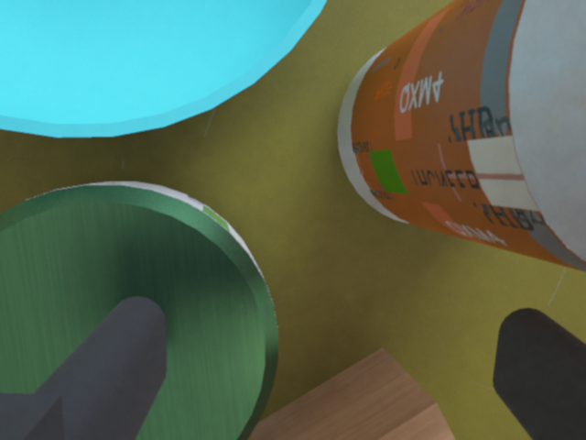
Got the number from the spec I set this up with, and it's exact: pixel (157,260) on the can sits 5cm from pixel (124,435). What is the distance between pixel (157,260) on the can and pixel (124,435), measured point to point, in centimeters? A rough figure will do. It comes to 5cm.
